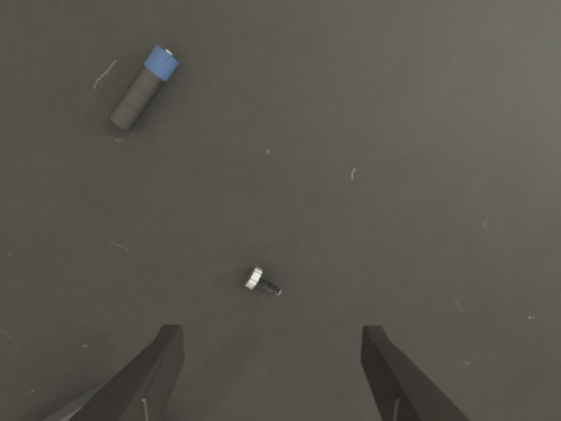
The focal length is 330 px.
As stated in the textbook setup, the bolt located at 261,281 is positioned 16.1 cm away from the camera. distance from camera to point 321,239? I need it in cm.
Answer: 16.4
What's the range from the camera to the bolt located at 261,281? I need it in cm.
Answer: 16.1
